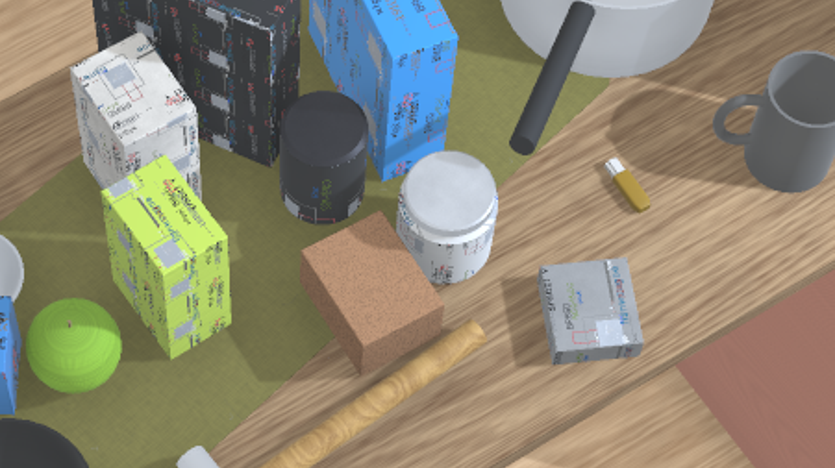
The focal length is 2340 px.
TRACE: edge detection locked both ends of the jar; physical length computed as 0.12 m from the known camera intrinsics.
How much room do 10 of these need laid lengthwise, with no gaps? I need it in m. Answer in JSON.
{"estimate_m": 1.2}
